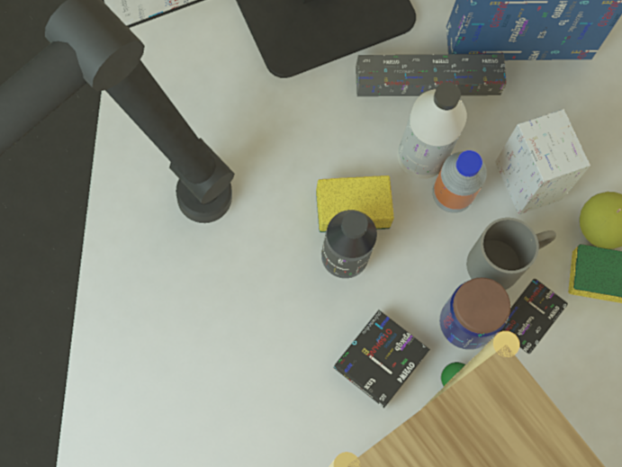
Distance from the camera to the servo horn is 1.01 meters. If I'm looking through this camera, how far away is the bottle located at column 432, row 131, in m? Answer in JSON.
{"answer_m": 1.38}
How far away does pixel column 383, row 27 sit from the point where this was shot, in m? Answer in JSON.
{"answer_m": 1.57}
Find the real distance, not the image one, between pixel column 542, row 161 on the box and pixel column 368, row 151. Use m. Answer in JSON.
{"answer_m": 0.24}
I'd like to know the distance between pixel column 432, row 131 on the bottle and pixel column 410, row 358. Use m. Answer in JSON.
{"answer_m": 0.28}
